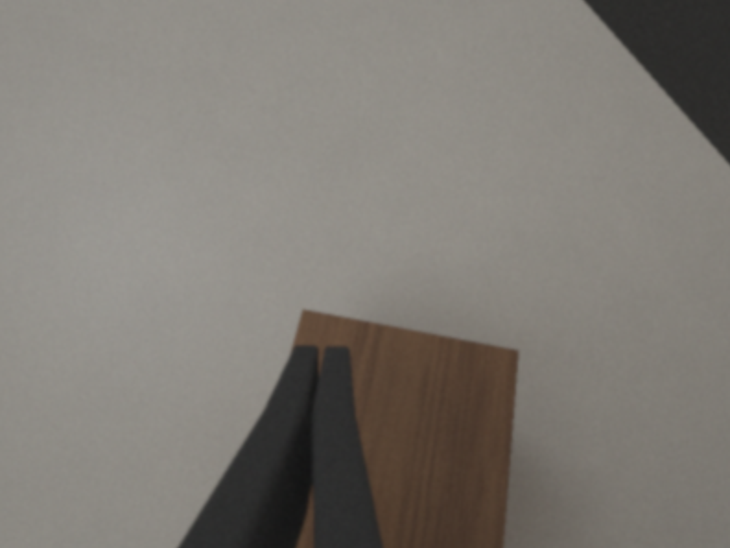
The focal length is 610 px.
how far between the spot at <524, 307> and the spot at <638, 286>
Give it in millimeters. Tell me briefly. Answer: My estimate is 43 millimeters.
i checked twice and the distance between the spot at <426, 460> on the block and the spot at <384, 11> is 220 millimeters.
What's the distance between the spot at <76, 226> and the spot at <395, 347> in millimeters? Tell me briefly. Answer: Straight line: 139 millimeters.
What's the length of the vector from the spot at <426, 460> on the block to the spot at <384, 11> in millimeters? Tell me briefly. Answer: That's given as 220 millimeters.
